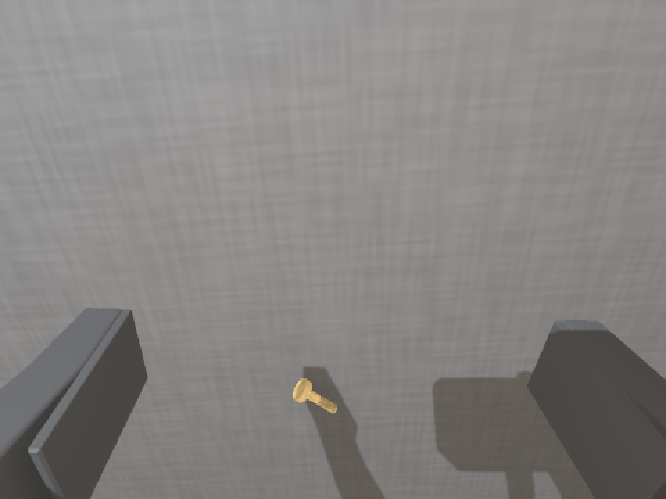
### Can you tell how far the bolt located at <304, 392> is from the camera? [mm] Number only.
239

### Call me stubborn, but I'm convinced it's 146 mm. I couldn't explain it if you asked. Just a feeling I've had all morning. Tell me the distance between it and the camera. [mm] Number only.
239

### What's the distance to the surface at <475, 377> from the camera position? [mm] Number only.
257

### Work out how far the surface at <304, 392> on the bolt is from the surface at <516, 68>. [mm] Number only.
204

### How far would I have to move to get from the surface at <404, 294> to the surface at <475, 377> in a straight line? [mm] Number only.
84

